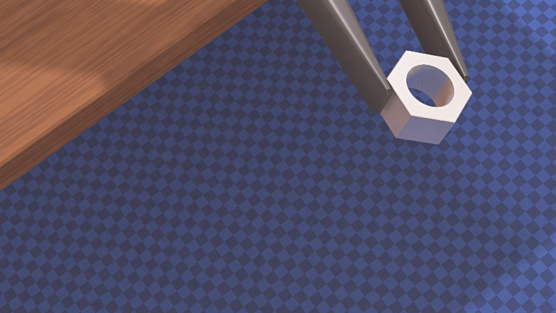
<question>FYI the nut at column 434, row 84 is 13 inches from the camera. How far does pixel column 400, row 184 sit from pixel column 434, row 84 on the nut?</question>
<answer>Around 31.1 inches</answer>
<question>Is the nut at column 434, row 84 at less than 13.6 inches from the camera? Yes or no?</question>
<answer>Yes</answer>
